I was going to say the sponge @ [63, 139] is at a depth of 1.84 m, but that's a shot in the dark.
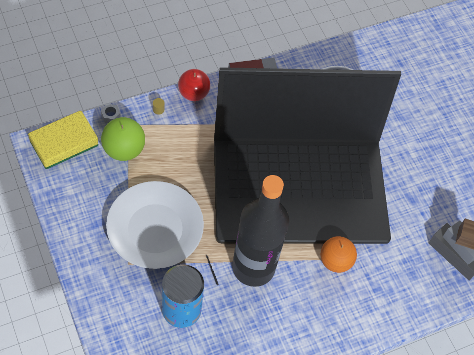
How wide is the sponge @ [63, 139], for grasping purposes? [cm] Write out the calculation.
Depth ≈ 158.4 cm
Edge pixels: (55, 121), (72, 157)
Apparent size = √((72 − 55)² + (157 − 121)²) = 40 px
Focal length ≈ 870 px
Actual size = depth × apparent size ÷ focal length = 158.4 × 40 ÷ 870 = 7.3 cm
